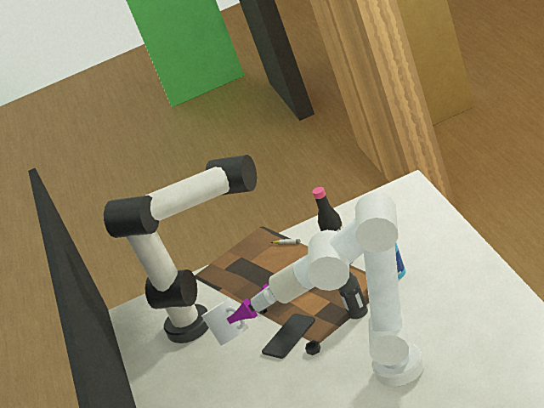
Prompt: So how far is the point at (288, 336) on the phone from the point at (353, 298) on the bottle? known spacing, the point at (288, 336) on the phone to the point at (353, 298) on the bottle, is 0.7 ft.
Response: 0.7 ft.

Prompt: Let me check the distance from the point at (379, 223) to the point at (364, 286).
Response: 2.2 ft.

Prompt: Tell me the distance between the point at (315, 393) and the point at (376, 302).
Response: 1.1 ft.

